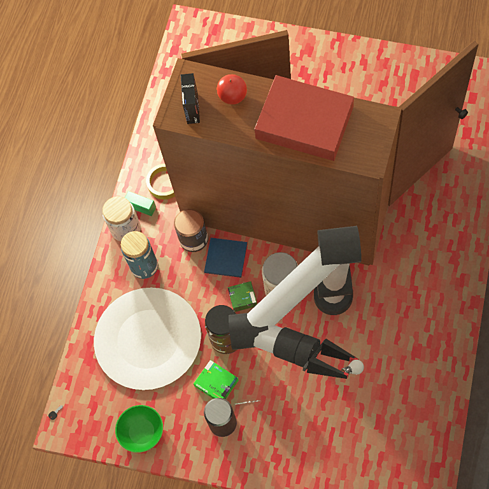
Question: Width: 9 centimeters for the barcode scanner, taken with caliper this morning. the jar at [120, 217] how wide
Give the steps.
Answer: Depth ≈ 244.7 cm
Endpoints: (106, 224), (134, 210)
Size in the image = √((134 - 106)² + (224 - 210)²) = 31 px
Focal length ≈ 990 px
Real size = depth · size in the image / focal length = 244.7 · 31 / 990 = 7.7 cm
